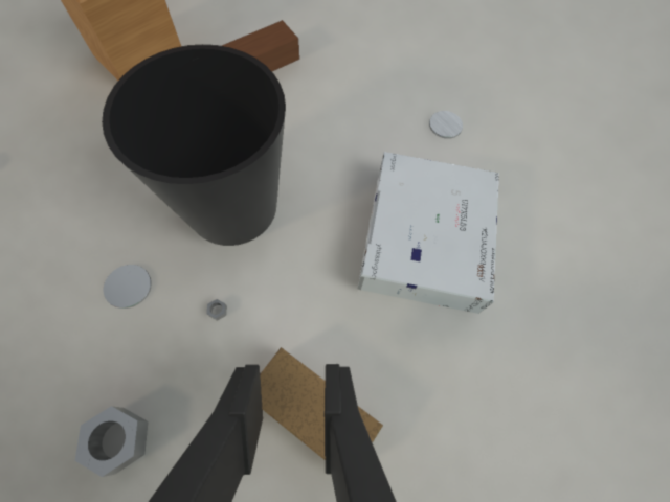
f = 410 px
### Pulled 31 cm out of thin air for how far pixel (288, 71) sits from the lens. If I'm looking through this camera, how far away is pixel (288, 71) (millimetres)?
303

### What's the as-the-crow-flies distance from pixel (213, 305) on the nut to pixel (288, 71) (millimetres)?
182

